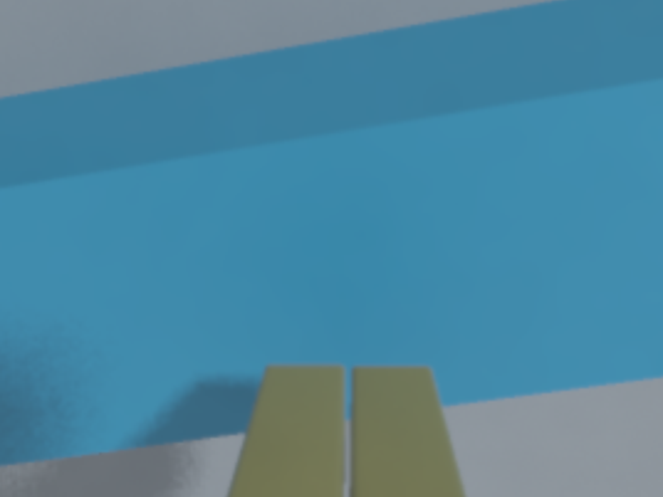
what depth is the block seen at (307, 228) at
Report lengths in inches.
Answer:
approximately 4.2 inches
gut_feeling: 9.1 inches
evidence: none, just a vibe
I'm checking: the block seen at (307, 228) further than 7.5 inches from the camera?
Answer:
no
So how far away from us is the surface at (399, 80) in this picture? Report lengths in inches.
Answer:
approximately 4.6 inches
